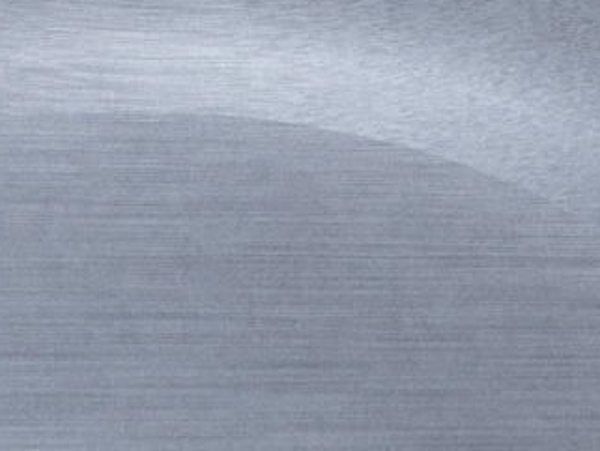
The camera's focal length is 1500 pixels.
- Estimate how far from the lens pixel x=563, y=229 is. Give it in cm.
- 23.1 cm
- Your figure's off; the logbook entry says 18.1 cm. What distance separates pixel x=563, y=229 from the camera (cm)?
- 18.1 cm
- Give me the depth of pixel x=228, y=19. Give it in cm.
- 22.4 cm
